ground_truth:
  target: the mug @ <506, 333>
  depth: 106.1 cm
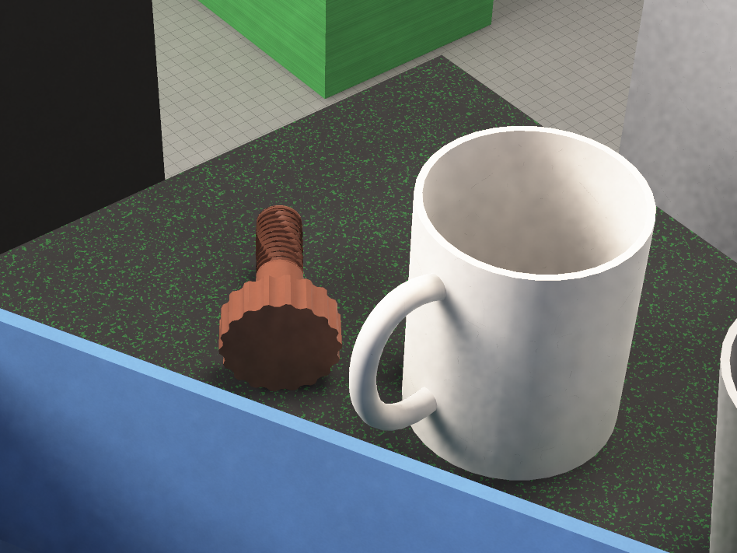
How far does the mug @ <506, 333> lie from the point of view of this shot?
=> 106.1 cm
